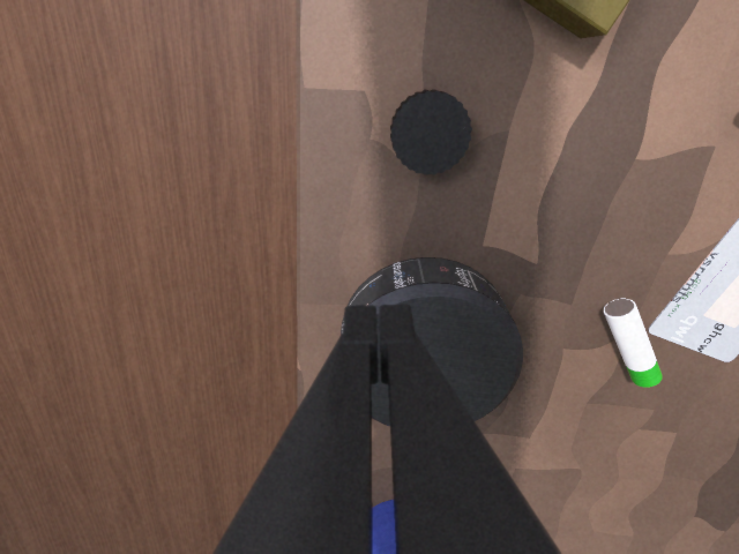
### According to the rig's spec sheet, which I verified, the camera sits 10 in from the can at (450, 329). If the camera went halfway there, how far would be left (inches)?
5 in

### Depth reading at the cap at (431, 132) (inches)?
9.2 in

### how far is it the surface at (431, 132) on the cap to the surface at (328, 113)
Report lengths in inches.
2.4 in

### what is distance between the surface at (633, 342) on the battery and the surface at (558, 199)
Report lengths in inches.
4.5 in

